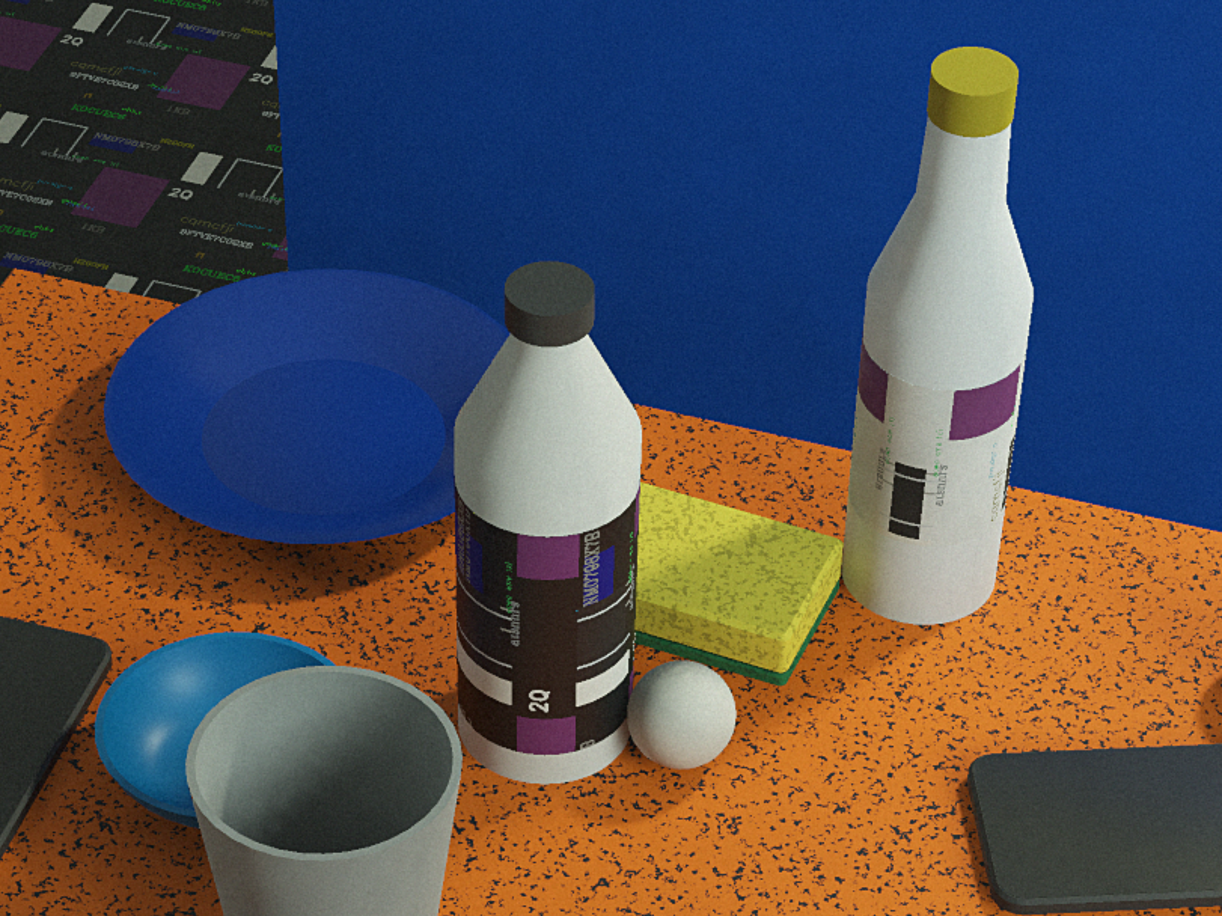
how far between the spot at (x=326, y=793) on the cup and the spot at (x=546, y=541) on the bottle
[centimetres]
approximately 11.4 centimeters
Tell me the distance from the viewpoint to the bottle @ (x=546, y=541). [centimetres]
approximately 118.4 centimeters
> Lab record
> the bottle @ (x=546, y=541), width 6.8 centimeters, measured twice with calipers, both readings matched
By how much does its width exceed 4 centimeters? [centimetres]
2.8 centimeters
